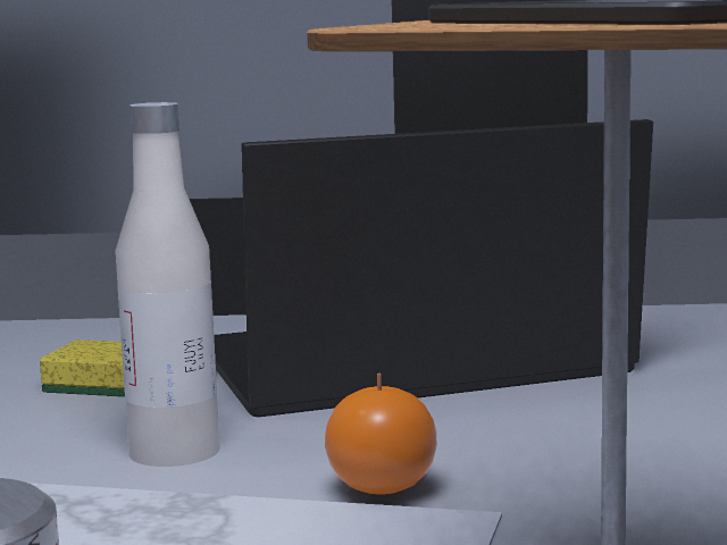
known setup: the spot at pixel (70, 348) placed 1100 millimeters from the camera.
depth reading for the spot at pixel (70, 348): 1100 millimeters
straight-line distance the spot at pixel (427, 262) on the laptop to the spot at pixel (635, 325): 188 millimeters
